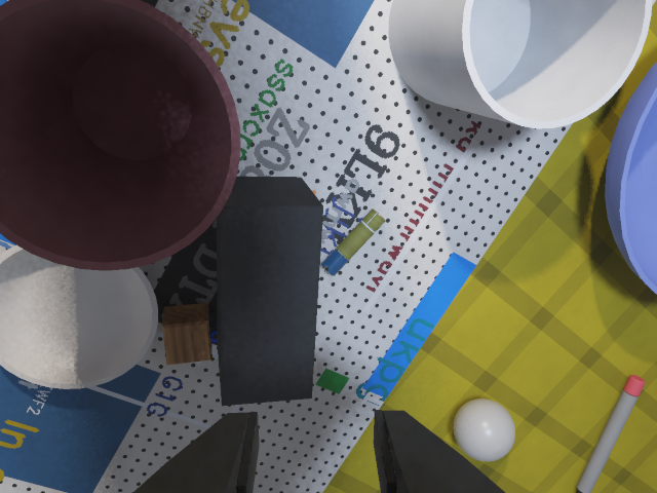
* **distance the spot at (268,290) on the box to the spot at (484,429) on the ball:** 18 cm
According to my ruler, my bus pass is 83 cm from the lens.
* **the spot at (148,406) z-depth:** 33 cm
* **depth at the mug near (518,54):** 30 cm
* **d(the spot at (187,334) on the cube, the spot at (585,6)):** 25 cm
